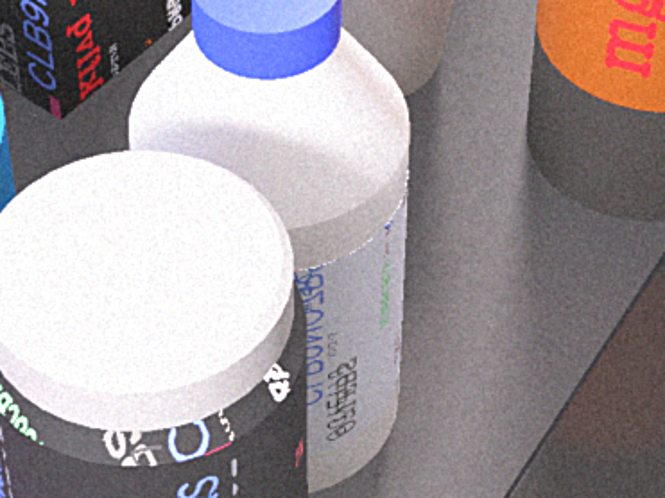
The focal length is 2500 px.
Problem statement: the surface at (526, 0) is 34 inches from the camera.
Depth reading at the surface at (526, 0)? 34 inches.
